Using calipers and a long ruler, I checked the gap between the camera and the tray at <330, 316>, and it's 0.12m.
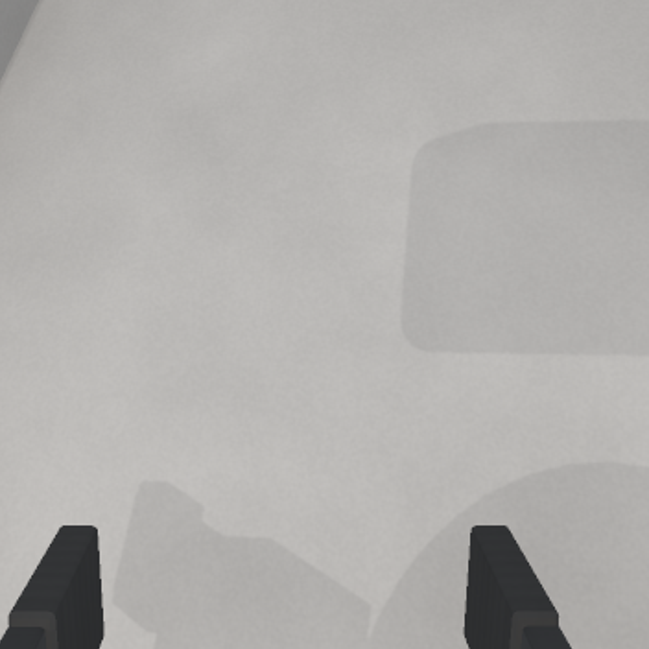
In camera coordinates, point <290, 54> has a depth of 0.137m.
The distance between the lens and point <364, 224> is 0.125m.
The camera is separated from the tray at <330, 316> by 0.12m.
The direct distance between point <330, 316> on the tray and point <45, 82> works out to 0.077m.
